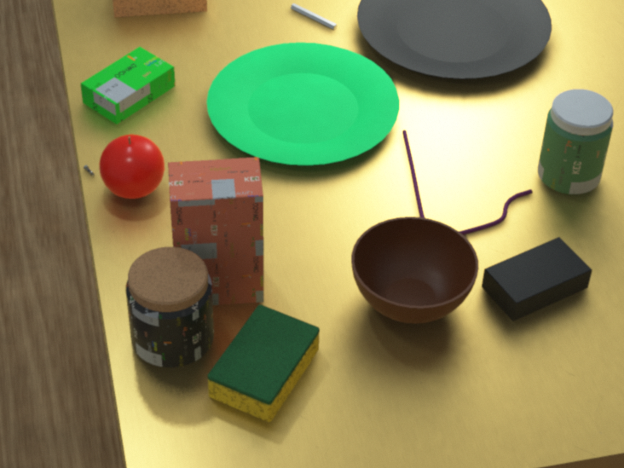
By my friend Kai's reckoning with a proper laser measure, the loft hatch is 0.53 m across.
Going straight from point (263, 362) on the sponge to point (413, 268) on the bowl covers 0.24 m.
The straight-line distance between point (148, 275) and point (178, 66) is 0.49 m.
